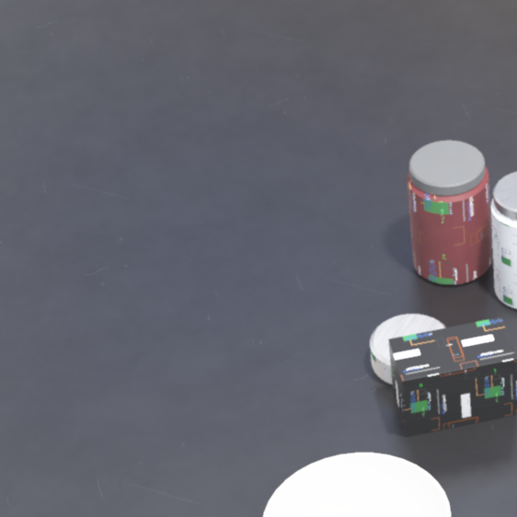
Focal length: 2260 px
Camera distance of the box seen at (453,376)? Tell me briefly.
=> 7.5 ft from the camera.
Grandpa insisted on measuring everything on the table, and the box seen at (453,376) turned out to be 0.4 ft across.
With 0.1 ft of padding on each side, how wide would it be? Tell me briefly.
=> It works out to 0.6 ft.
